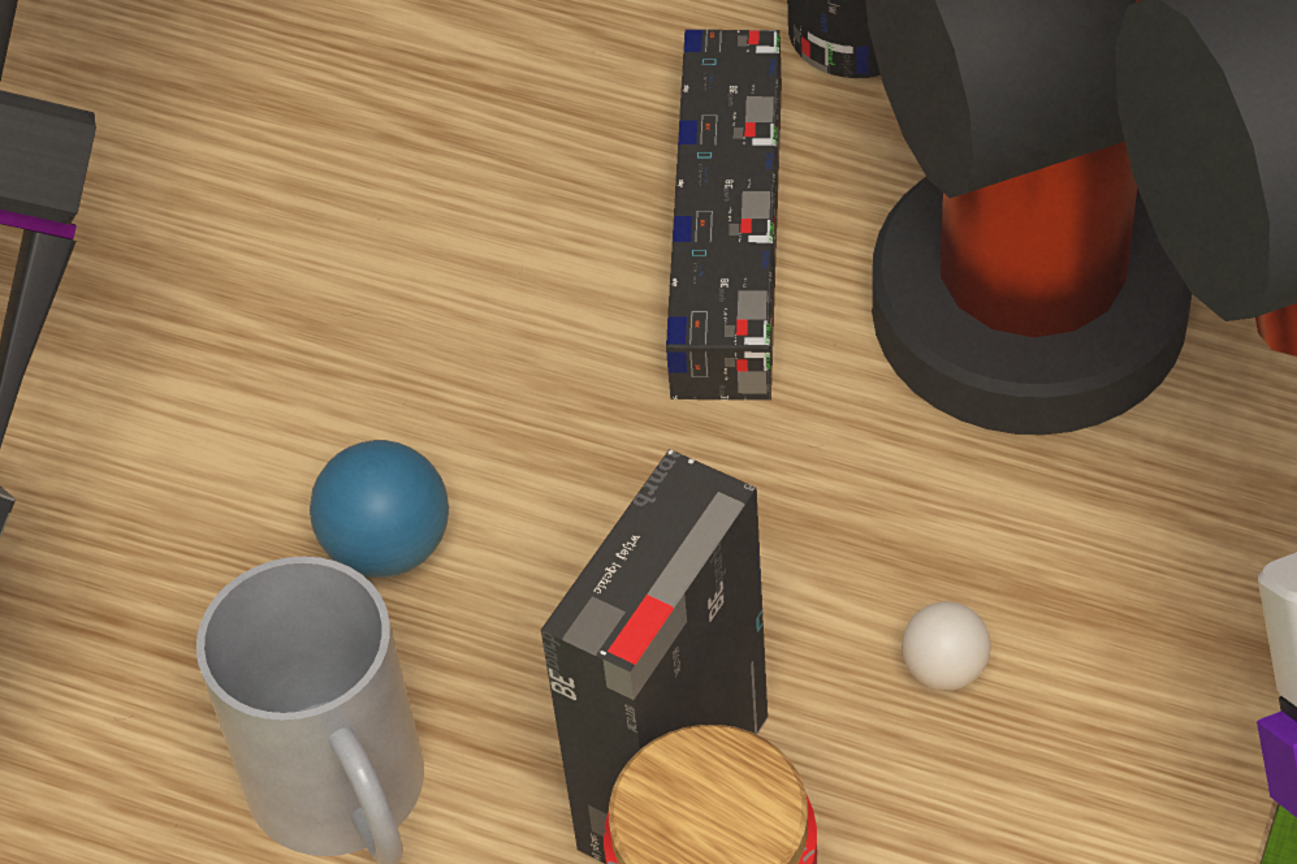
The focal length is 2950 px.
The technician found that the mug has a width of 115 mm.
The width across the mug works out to 115 mm.
